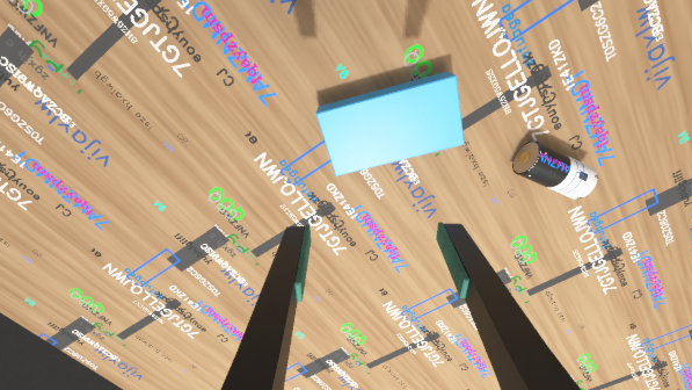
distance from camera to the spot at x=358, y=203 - 0.264 m
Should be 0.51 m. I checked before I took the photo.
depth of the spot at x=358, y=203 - 0.51 m
